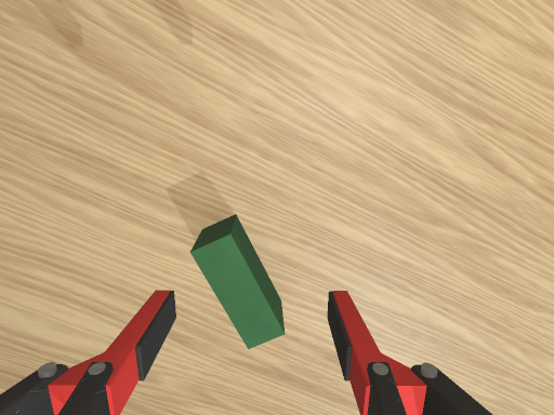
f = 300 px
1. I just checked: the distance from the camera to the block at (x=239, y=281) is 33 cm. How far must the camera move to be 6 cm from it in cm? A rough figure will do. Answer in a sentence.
It works out to 27 cm.
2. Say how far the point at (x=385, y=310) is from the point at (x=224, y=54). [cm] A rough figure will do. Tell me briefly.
Straight line: 39 cm.
